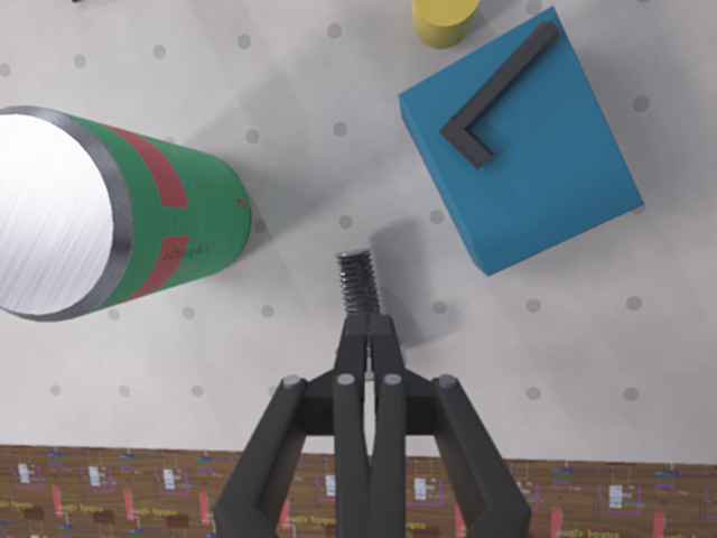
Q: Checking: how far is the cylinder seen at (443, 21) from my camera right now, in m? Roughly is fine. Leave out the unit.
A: 0.19
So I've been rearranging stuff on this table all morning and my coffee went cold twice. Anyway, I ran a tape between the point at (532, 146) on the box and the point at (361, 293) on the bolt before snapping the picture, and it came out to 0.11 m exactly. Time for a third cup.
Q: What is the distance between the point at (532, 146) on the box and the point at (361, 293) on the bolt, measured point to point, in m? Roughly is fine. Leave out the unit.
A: 0.11
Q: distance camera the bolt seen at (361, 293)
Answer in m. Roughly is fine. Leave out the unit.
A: 0.22
